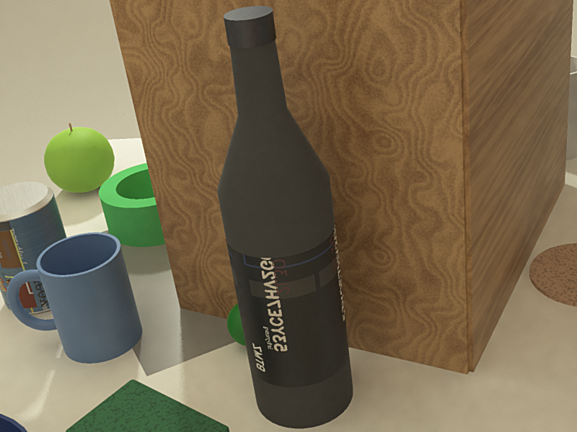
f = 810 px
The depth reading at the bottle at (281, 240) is 52.2 cm.
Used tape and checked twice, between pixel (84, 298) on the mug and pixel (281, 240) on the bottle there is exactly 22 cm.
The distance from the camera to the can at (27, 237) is 71.9 cm.
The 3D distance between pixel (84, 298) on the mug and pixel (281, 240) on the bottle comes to 22 cm.
